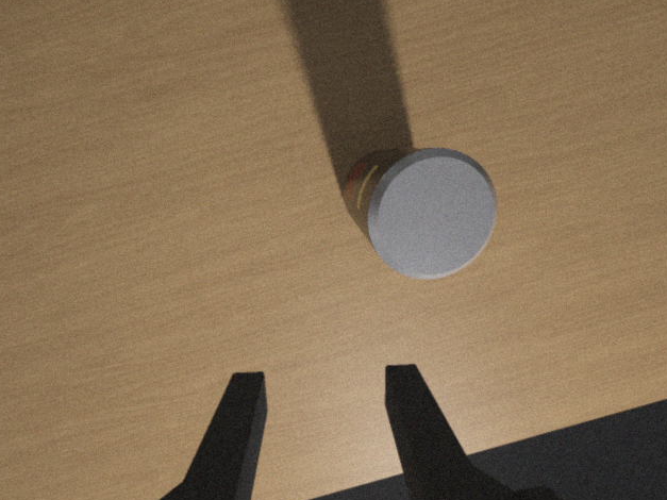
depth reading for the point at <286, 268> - 29.7 centimeters
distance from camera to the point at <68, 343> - 30 centimeters
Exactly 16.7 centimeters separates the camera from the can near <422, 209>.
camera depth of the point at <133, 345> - 30.5 centimeters
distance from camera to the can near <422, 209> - 16.7 centimeters
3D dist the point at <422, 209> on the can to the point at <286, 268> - 15.9 centimeters
